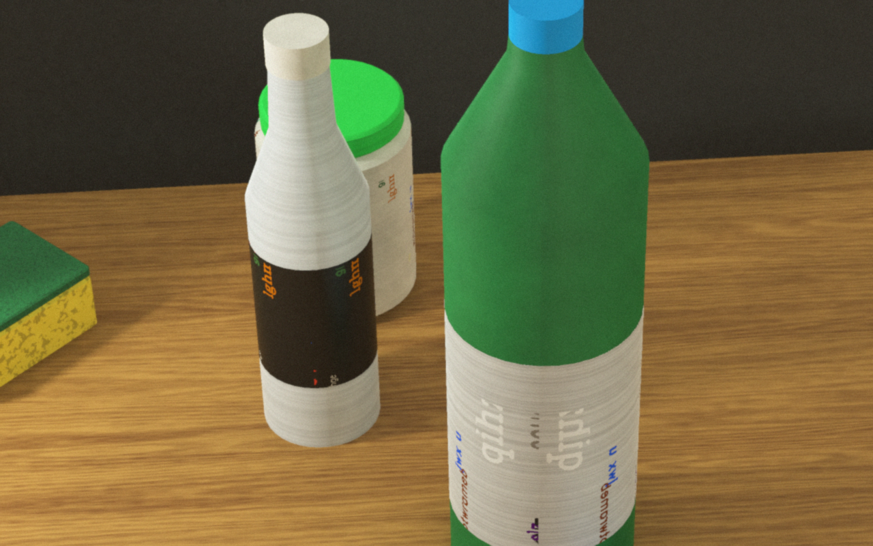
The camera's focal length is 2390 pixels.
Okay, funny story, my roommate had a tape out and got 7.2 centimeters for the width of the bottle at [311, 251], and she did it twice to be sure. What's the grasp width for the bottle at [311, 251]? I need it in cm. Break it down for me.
Actual span ≈ 7.2 cm (from the question)
There's nothing to calculate: the width is 7.2 cm.
